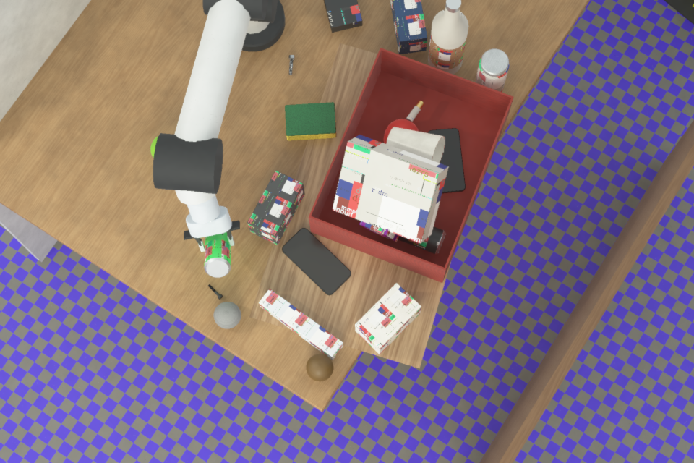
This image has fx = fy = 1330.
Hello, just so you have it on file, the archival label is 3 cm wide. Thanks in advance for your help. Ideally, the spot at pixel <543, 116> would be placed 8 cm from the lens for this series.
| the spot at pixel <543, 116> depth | 370 cm |
